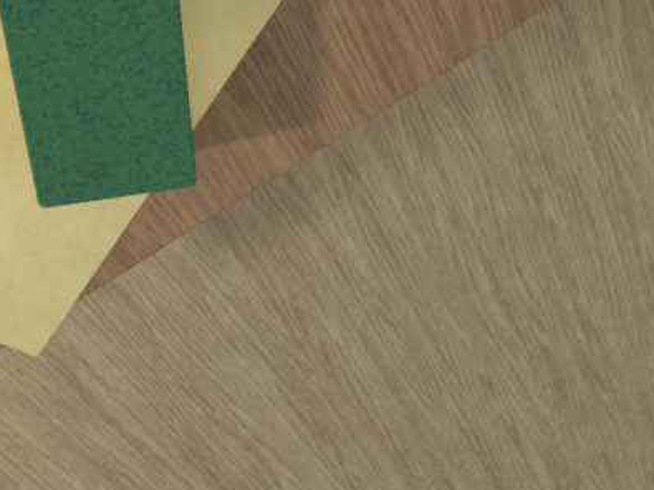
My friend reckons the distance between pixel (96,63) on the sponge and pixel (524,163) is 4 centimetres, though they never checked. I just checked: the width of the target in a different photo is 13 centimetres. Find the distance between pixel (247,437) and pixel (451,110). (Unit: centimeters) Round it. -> about 64 centimetres
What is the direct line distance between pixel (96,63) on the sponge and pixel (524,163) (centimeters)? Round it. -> about 102 centimetres
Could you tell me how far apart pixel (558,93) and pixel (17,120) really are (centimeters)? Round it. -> about 101 centimetres
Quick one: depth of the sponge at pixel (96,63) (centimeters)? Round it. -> about 27 centimetres
